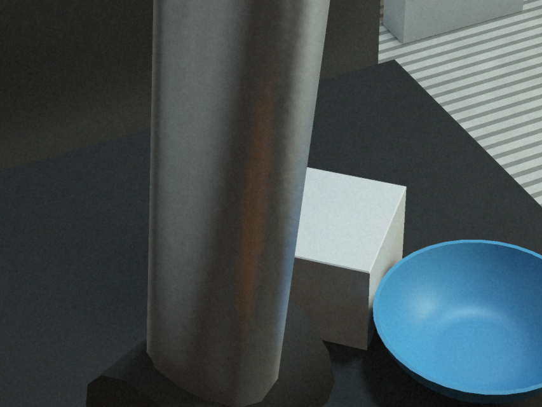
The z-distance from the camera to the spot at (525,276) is 85 cm.
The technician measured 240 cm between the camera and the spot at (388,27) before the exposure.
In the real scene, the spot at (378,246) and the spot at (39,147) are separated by 37 cm, point to point.
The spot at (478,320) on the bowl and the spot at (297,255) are 14 cm apart.
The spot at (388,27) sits 240 cm from the camera.
